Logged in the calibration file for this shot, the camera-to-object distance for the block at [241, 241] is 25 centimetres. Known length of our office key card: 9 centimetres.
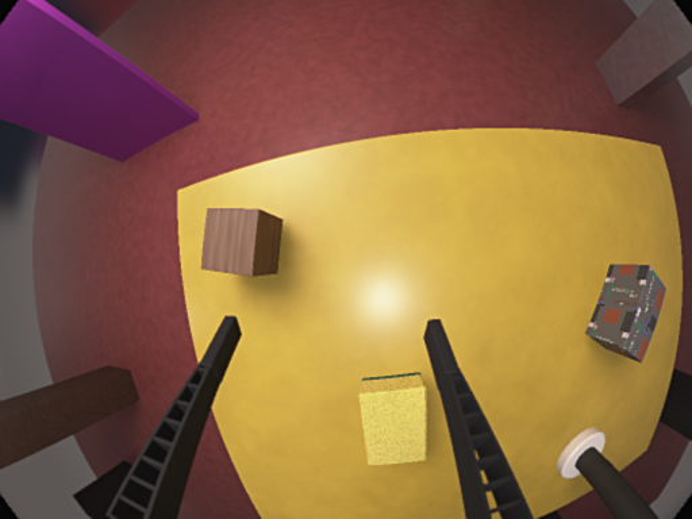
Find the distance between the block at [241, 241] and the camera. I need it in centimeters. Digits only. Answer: 25
